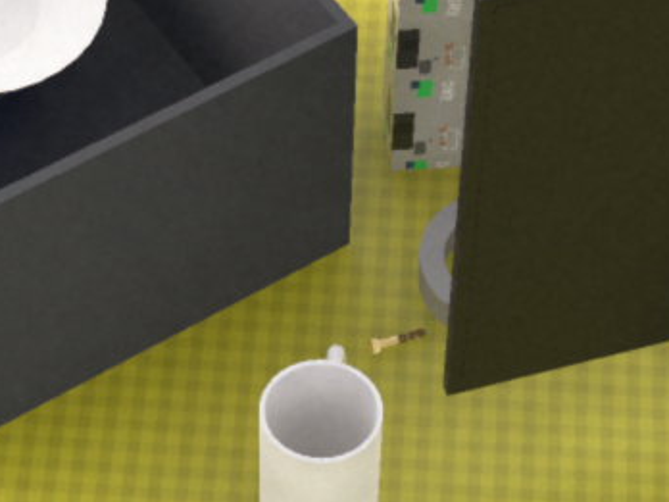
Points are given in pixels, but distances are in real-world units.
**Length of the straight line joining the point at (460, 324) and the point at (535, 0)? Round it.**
Approximately 0.3 meters.

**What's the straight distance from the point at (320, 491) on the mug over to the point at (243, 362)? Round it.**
Approximately 0.2 meters.

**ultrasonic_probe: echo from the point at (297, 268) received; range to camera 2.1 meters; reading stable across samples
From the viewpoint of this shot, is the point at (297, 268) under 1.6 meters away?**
No.

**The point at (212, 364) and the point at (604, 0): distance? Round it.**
Approximately 0.5 meters.

